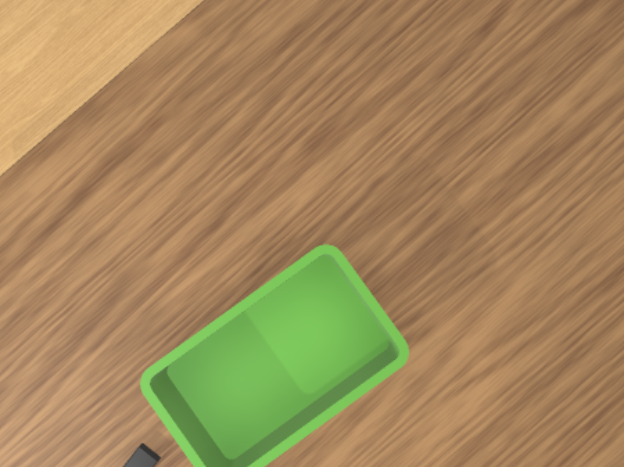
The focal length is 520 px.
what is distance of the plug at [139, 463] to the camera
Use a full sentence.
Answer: The camera is separated from the plug at [139, 463] by 38.1 cm.
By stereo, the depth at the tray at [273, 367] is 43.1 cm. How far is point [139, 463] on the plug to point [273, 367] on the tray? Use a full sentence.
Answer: Between point [139, 463] on the plug and point [273, 367] on the tray, the distance is 13.4 cm.
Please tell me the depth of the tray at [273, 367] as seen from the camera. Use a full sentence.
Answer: The range from the camera to the tray at [273, 367] is 43.1 cm.
